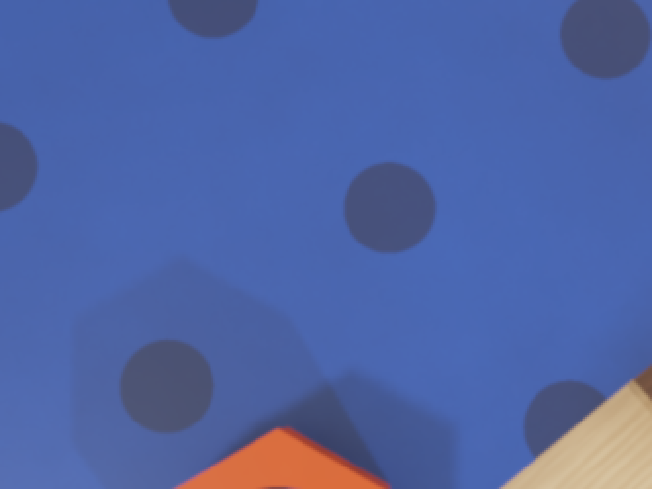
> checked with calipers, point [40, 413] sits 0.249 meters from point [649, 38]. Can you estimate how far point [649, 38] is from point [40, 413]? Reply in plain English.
It's 0.249 meters, as stated.
